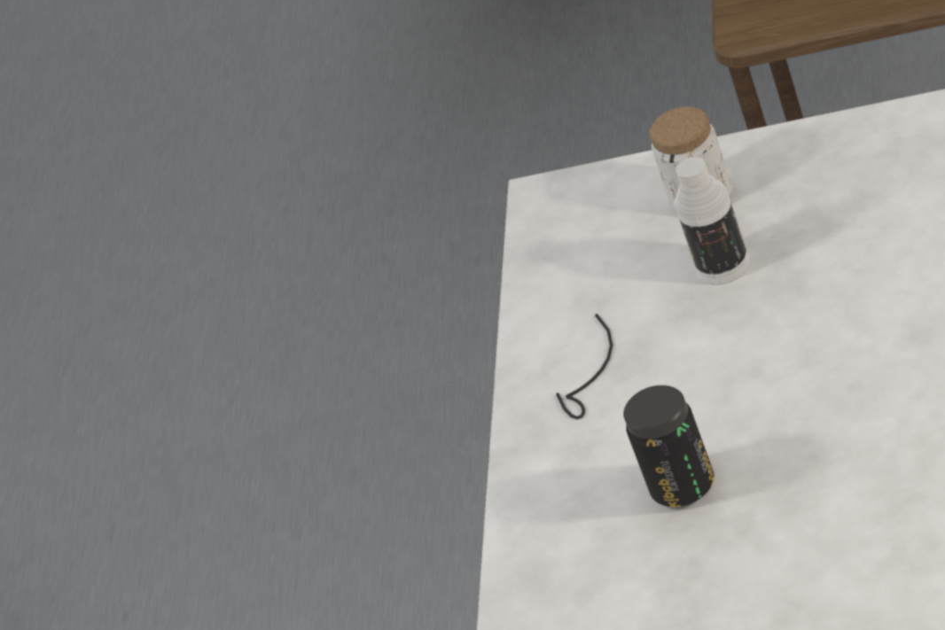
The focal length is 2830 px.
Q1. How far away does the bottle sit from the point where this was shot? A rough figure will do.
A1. Around 280 cm.

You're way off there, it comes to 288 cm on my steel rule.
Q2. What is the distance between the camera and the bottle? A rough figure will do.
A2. You said it's 288 cm.

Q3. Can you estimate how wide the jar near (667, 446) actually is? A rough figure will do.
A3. 6 cm wide.

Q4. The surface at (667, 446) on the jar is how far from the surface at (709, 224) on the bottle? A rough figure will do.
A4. It comes to 32 cm.

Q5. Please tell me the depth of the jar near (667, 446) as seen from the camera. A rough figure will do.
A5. That's 265 cm.

